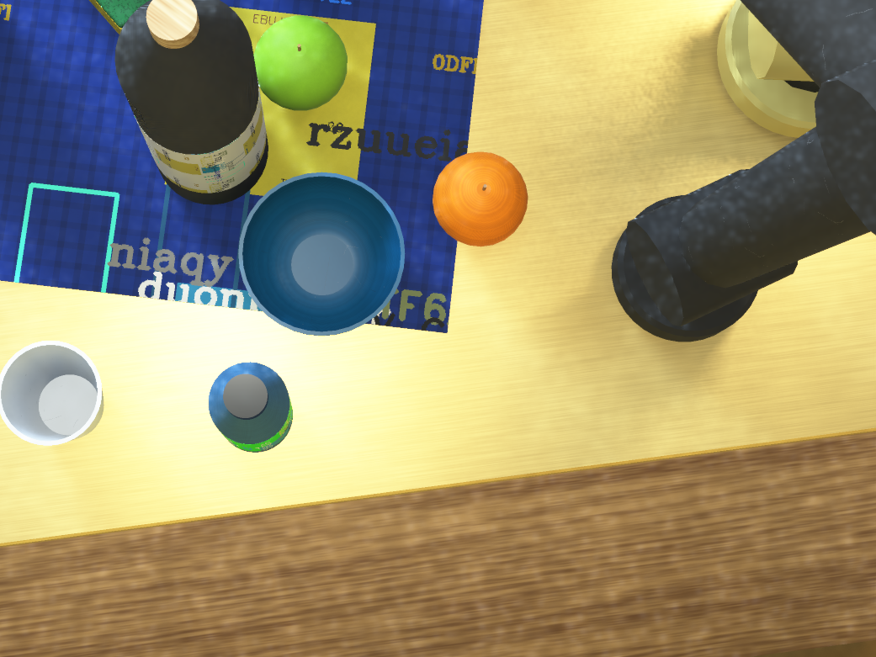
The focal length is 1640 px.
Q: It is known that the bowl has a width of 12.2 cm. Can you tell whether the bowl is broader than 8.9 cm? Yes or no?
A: Yes
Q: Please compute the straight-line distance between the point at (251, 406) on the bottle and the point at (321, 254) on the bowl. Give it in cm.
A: It comes to 19.1 cm.
